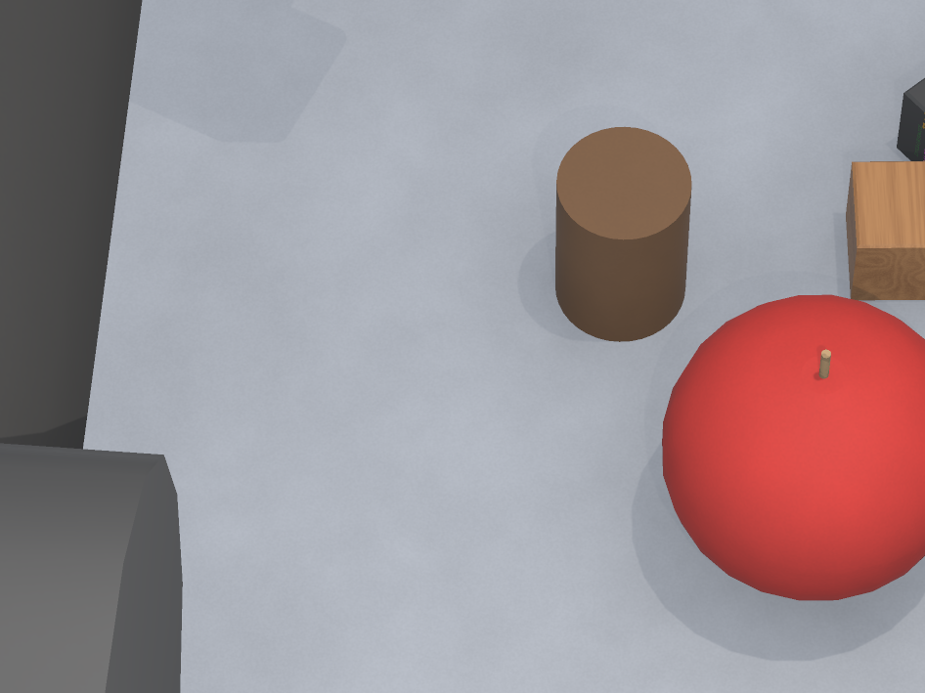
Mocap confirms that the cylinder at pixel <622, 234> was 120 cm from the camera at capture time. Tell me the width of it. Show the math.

Depth = 120.0 cm, as given
Opposite edges: (555, 233), (687, 235)
Span in the image = √((687 − 555)² + (235 − 233)²) = 132 px
Focal length ≈ 4390 px
True span = depth × span in the image ÷ focal length = 120.0 × 132 ÷ 4390 = 3.6 cm
